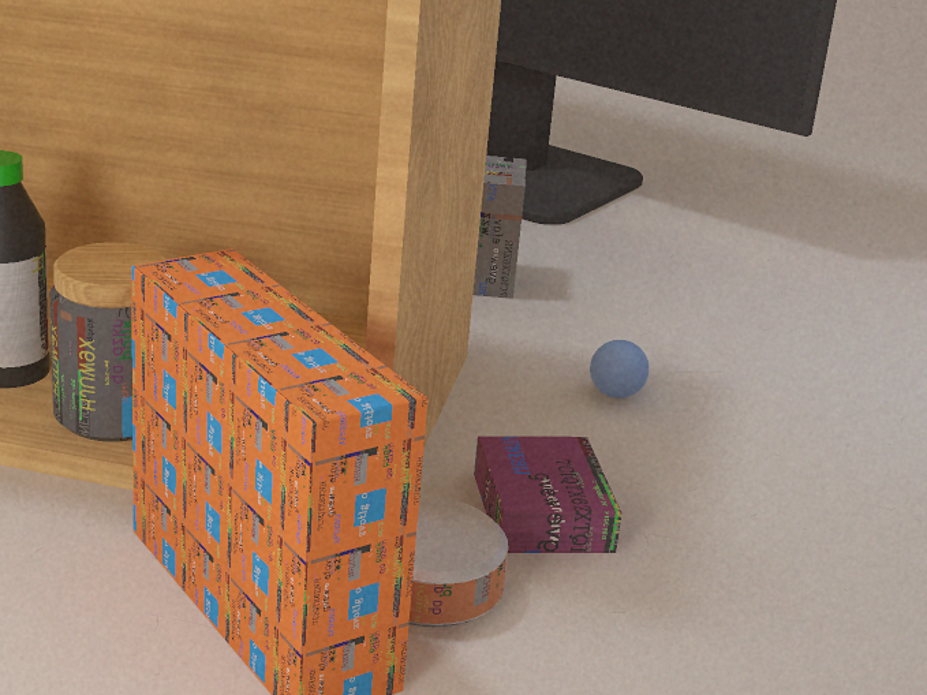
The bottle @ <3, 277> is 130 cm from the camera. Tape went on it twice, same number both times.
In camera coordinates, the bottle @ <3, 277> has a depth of 130 cm.
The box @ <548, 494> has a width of 10 cm.
